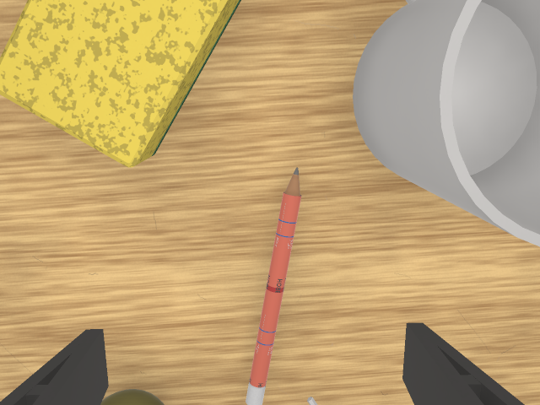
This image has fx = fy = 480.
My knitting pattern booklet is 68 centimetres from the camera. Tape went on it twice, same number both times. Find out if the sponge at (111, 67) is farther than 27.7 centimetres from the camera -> No.
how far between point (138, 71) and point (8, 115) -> 8.2 centimetres.
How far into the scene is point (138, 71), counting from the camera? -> 17.6 centimetres.
